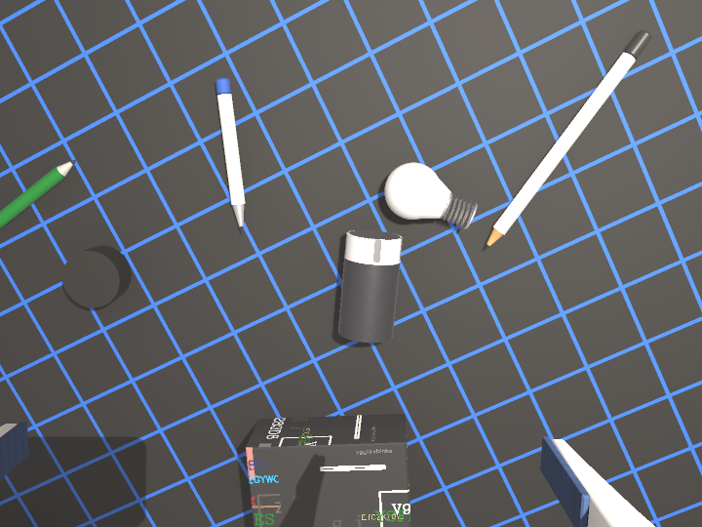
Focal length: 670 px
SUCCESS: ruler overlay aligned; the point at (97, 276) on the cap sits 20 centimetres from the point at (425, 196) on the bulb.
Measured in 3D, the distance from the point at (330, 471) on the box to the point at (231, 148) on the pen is 19.6 centimetres.
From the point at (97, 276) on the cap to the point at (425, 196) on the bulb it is 20 centimetres.
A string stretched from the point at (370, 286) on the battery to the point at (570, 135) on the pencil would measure 14.2 centimetres.
